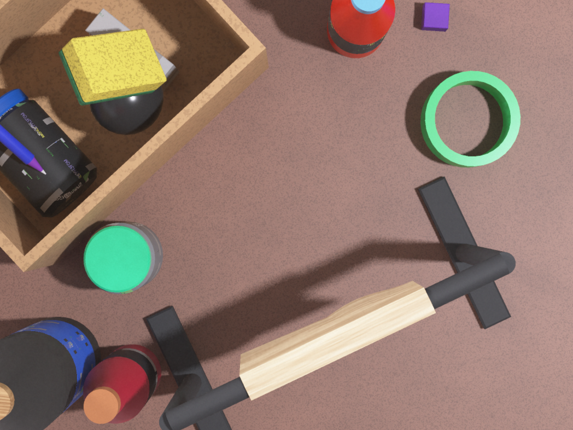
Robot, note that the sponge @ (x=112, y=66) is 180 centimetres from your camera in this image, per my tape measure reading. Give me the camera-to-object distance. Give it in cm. 180 centimetres.
